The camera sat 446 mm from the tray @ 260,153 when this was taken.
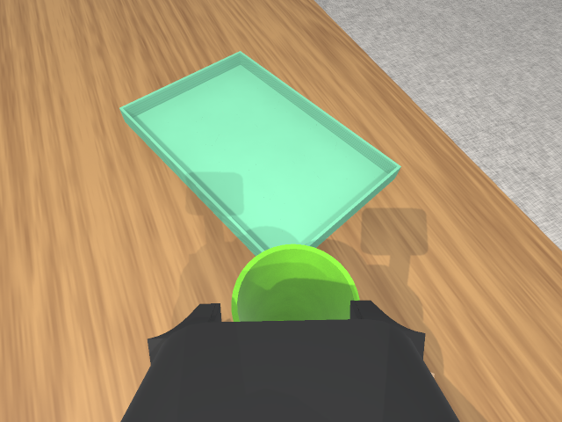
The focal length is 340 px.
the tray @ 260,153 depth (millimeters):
446
